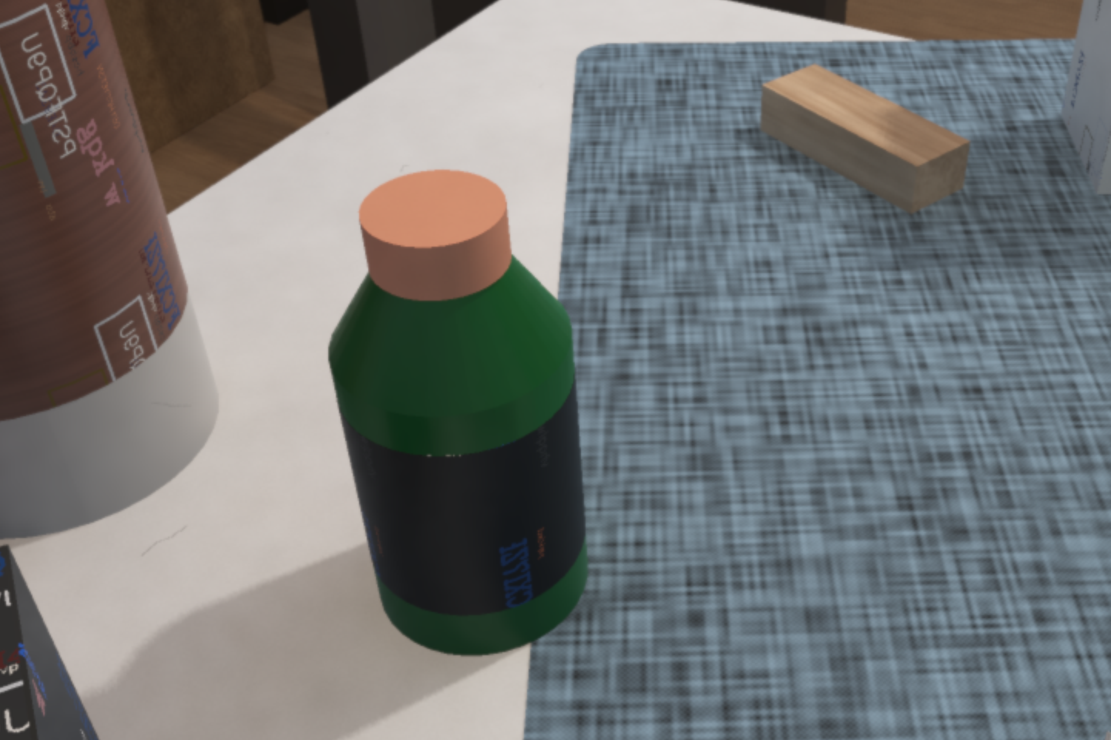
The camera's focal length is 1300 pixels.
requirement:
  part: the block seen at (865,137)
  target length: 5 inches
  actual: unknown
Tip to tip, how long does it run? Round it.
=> 3 inches
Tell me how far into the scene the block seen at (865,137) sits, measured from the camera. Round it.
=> 19 inches
